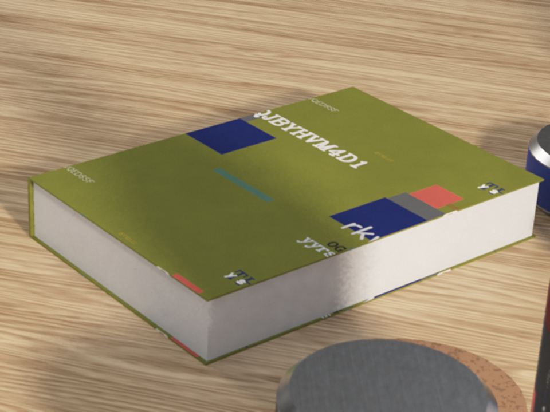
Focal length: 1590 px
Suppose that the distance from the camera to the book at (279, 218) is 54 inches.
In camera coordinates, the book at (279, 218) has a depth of 54 inches.
